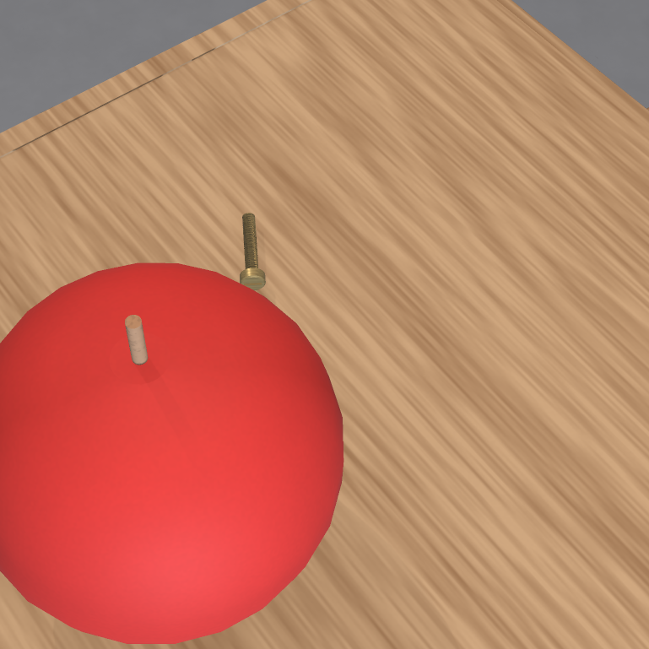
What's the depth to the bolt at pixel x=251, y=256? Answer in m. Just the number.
0.268
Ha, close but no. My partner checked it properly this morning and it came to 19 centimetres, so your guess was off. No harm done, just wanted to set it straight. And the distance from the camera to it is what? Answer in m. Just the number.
0.19
